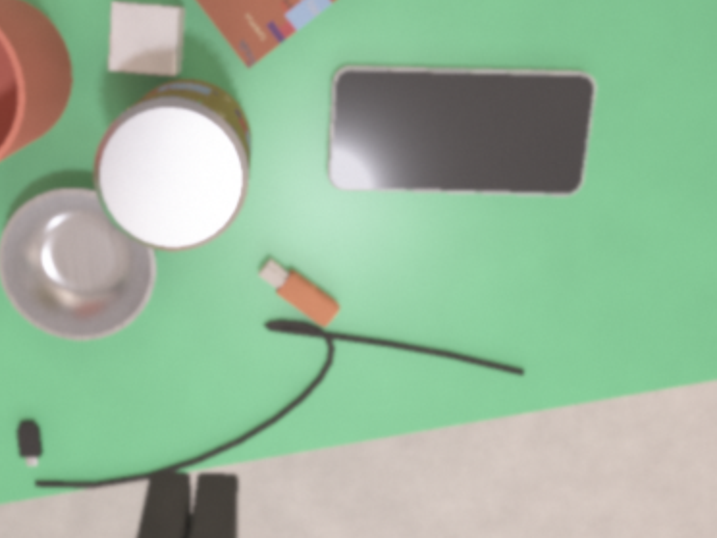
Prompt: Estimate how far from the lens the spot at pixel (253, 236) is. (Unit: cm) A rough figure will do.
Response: roughly 50 cm

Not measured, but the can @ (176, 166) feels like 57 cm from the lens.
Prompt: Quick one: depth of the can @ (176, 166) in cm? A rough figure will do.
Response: roughly 38 cm

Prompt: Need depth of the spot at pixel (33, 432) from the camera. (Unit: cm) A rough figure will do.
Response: roughly 52 cm

